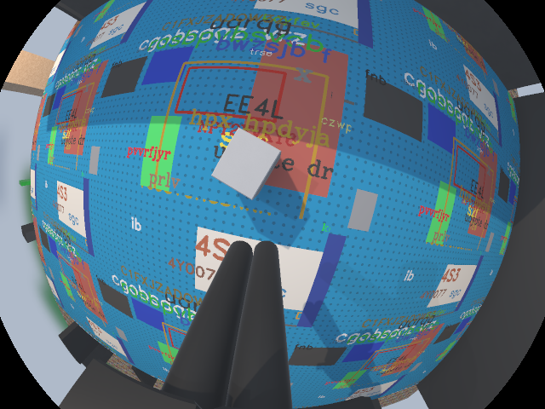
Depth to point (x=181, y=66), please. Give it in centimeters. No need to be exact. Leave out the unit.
17
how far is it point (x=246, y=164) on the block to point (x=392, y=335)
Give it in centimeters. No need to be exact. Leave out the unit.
38
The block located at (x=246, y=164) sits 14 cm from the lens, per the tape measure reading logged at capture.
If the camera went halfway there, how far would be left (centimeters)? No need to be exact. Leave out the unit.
7
